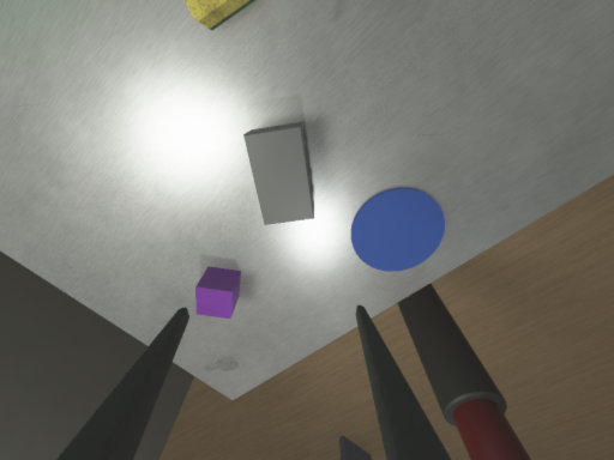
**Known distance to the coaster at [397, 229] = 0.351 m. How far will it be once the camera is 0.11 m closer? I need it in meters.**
0.241 m

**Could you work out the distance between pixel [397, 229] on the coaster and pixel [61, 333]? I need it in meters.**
0.706 m

